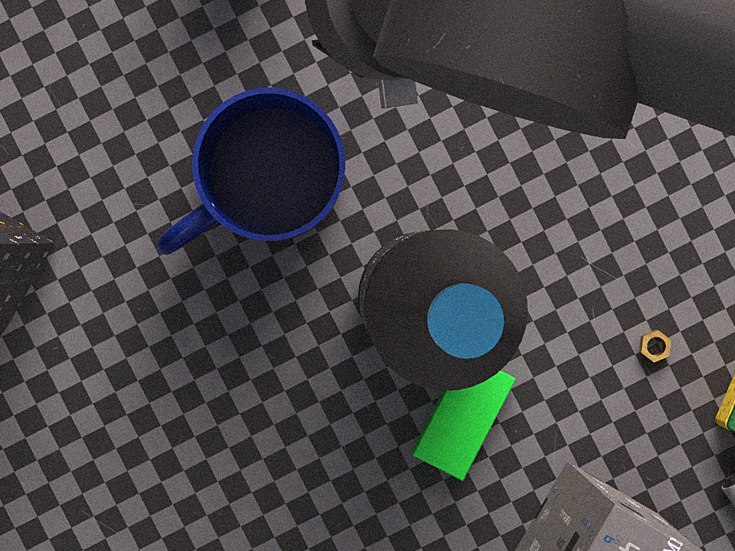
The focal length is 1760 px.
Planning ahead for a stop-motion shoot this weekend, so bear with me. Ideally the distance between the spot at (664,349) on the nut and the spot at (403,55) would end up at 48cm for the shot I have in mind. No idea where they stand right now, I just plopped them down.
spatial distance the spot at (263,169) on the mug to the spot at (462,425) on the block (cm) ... 18
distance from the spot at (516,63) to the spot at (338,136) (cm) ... 33
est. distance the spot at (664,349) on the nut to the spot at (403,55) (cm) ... 46
